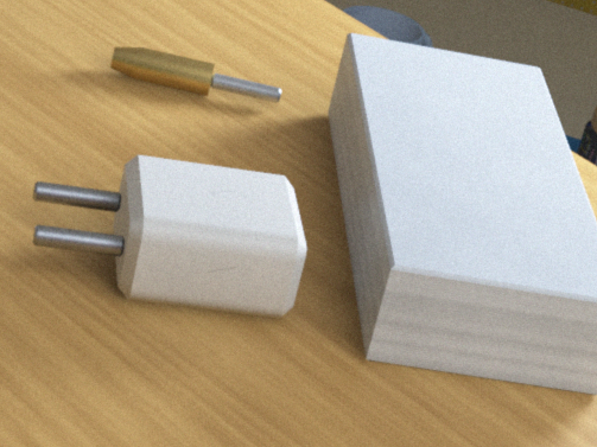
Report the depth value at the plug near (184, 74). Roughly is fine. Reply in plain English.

Its depth is about 53cm.

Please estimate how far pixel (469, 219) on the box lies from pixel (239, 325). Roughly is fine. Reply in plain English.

Roughly 6cm.

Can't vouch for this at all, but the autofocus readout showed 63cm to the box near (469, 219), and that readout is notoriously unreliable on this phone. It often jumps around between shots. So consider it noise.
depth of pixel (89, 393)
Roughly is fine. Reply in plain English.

40cm or so.

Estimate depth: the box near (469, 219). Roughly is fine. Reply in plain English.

The depth is 45cm.

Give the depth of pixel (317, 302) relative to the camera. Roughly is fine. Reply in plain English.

Somewhere near 45cm.

